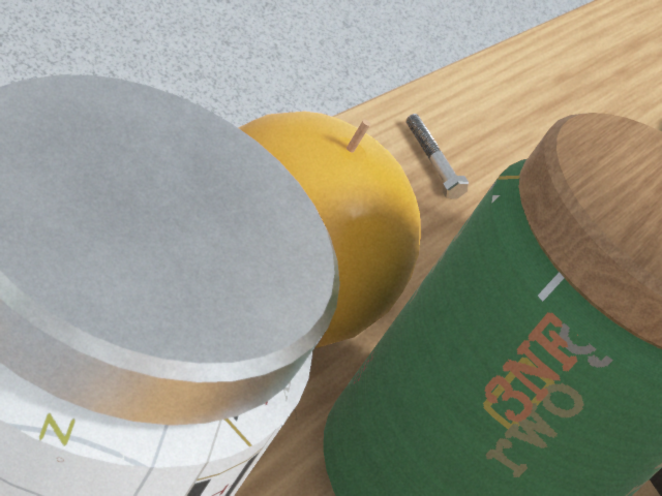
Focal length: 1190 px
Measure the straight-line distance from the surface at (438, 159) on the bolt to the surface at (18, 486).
~30.3 cm
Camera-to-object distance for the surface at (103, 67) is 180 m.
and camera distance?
180 m can't be right. It looks like about 176.6 cm.
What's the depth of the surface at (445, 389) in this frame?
~28.7 cm
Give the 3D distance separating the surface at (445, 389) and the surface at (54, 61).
~152.8 cm
